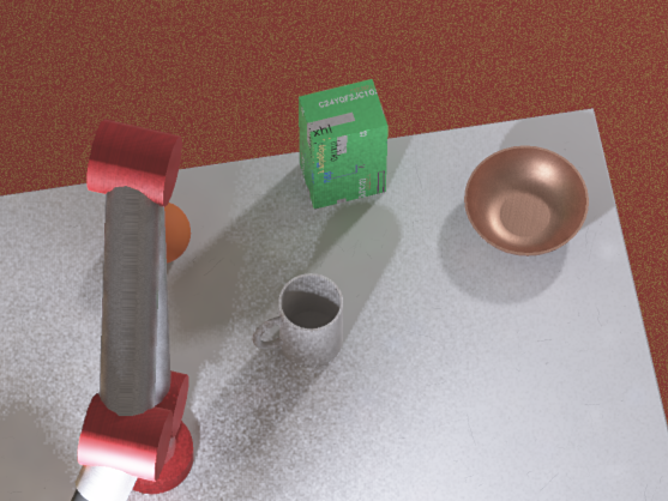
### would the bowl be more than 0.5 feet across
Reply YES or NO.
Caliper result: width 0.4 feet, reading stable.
NO

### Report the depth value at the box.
That's 11.4 feet.

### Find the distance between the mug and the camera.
Depth: 11.5 feet.

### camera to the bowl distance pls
11.7 feet.

